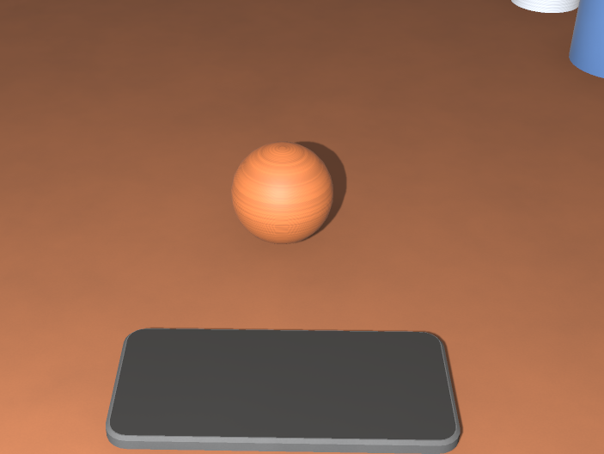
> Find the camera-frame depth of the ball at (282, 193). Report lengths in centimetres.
49.7 cm
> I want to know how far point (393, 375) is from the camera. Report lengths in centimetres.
43.4 cm
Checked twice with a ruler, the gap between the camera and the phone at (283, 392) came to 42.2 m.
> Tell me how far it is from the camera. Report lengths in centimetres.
Roughly 42.2 cm. The 42.2 m figure must have the wrong number or unit.
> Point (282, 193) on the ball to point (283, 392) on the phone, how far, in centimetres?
11.8 cm
